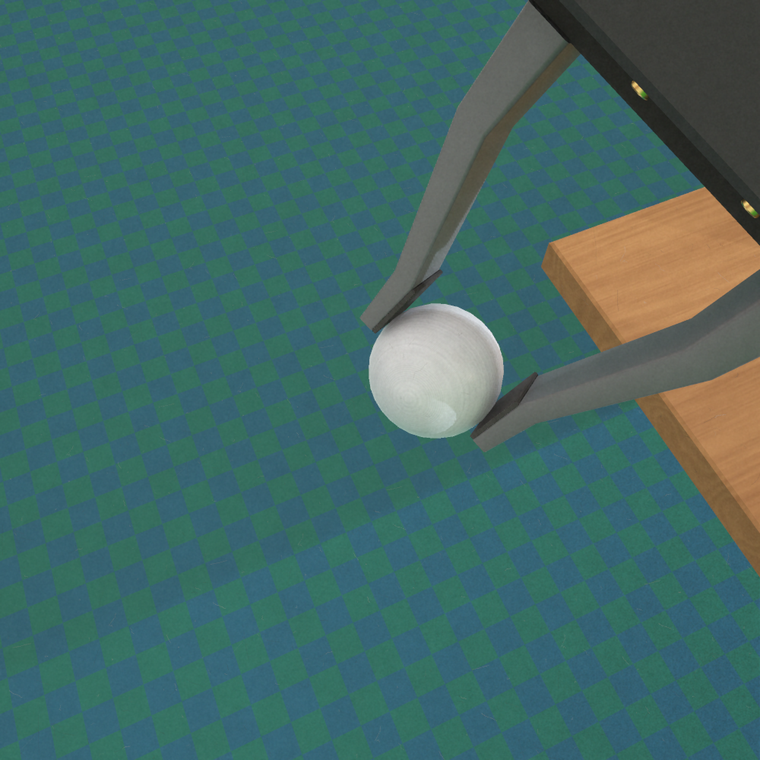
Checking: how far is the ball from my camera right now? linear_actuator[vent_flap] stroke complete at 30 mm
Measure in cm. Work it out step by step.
Real size ≈ 4.1 cm
Endpoints: (388, 418), (483, 323)
Size in pixels = √((483 - 388)² + (418 - 323)²) = 134 px
Focal length ≈ 700 px
Depth = focal length × real size / size in pixels = 700 × 4.1 / 134 = 21.4 cm
